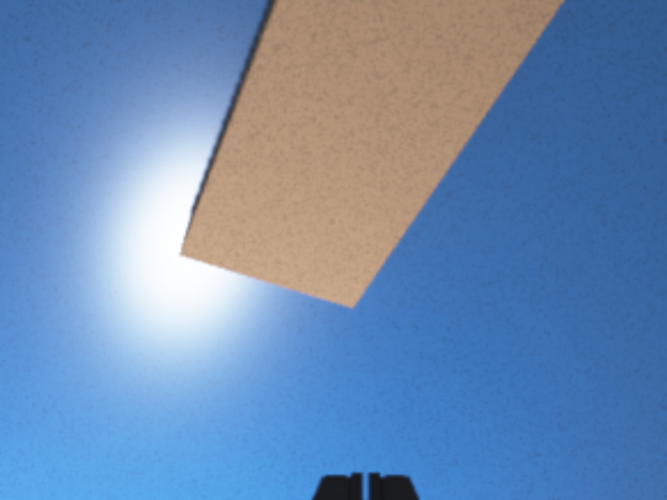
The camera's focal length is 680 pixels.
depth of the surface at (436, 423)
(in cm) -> 52.6 cm
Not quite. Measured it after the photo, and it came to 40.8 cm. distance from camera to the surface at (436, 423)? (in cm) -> 40.8 cm
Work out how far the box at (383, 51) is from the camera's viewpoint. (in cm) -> 22.2 cm
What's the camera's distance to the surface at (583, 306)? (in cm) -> 33.1 cm
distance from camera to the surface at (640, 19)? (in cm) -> 22.7 cm
